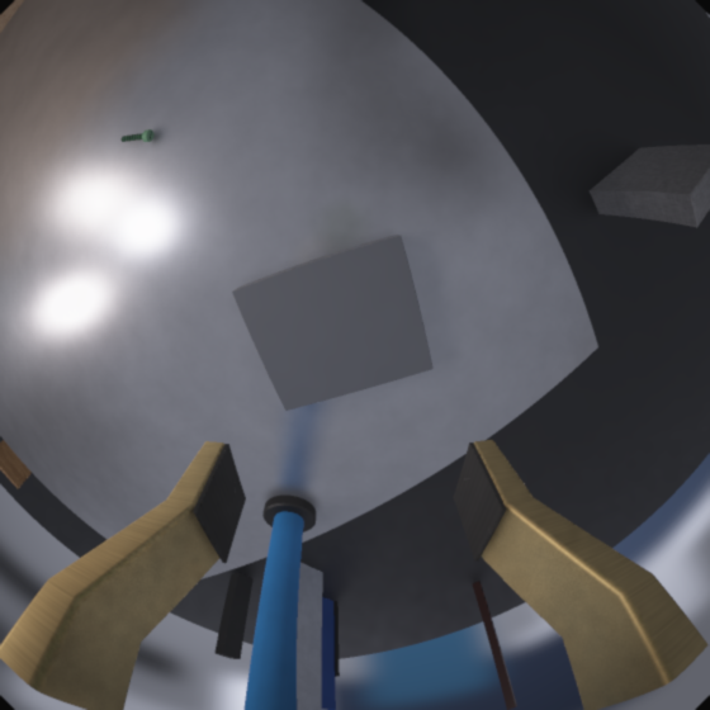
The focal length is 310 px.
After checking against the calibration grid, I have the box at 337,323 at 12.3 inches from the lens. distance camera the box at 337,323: 12.3 inches
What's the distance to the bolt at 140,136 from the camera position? roughly 8.7 inches
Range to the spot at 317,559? roughly 66.3 inches
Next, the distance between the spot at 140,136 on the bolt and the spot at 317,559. roughly 85 inches
